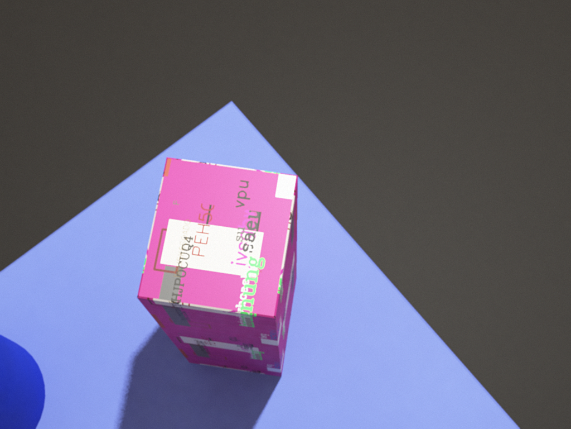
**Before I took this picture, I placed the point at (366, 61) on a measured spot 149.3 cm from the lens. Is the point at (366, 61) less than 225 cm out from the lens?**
yep

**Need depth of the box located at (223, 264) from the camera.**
around 41.5 cm

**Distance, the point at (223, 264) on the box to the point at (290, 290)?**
around 14.6 cm

